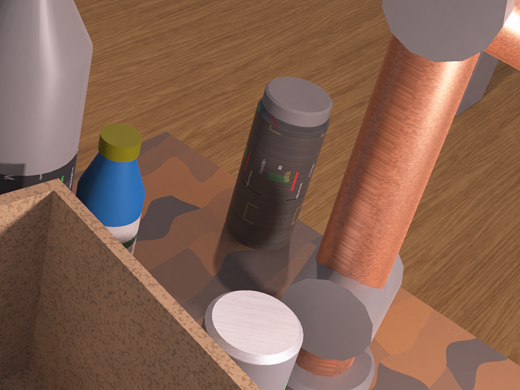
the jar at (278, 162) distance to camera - 79.8 cm.
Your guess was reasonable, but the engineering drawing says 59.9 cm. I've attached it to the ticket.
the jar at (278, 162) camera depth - 59.9 cm.
